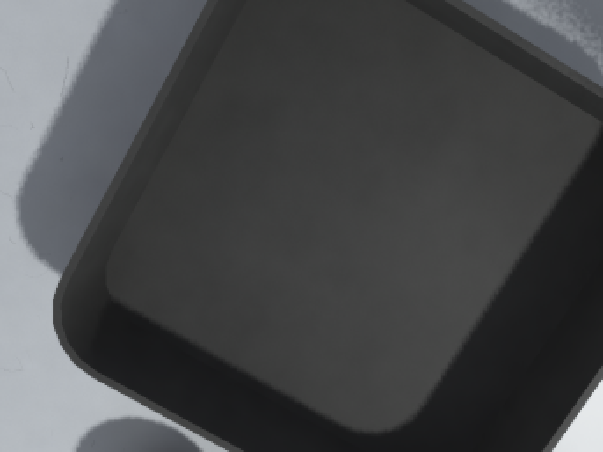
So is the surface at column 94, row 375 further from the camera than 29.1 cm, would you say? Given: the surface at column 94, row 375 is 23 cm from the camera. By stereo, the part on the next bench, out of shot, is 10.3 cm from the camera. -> No.
